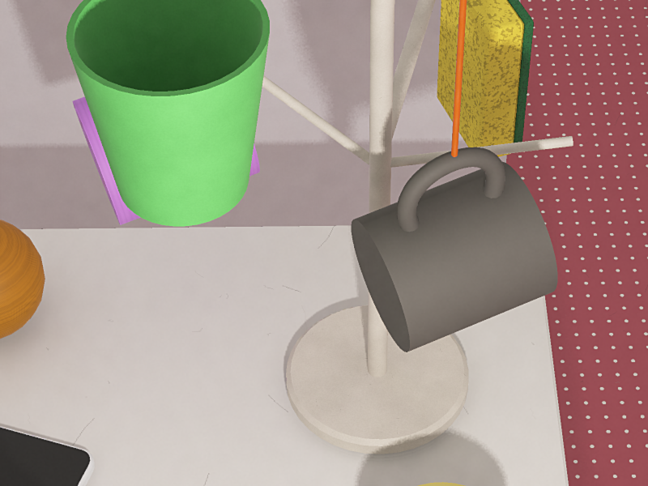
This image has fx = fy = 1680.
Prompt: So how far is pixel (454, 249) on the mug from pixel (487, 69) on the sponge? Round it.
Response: 0.23 meters

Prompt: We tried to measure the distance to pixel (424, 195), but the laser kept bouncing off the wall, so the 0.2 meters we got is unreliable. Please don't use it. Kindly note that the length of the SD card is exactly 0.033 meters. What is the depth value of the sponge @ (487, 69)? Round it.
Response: 1.03 meters

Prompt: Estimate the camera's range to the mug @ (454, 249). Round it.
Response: 0.83 meters

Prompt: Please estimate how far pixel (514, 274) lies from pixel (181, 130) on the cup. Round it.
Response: 0.23 meters

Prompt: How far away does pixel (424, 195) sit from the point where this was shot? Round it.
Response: 0.86 meters

